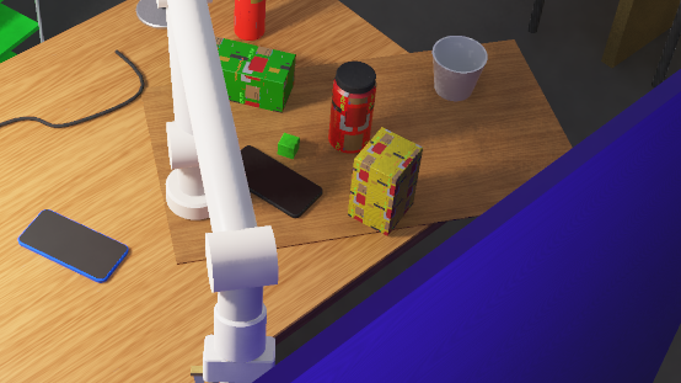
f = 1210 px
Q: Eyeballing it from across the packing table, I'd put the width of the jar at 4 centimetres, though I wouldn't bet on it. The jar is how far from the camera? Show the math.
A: Physical size ≈ 6.4 cm
Edge pixels: (331, 104), (372, 109)
Size in the image = √((372 - 331)² + (109 - 104)²) = 41 px
Depth = focal length × physical size / size in the image = 1210 × 6.4 / 41 = 188.9 cm
